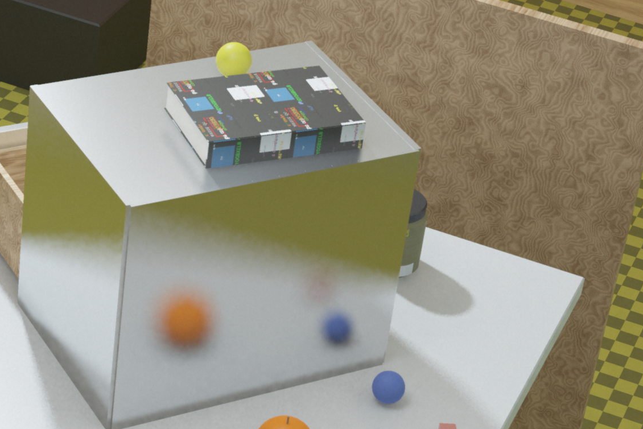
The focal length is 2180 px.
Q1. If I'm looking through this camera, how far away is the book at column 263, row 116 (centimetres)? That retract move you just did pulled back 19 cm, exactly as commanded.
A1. 245 cm

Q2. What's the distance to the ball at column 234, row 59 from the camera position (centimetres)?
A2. 256 cm

